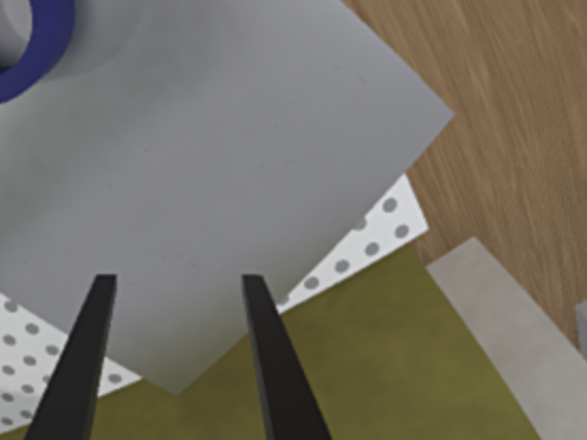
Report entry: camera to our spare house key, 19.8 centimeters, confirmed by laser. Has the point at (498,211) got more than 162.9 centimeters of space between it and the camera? no
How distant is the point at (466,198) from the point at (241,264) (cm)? 102.8
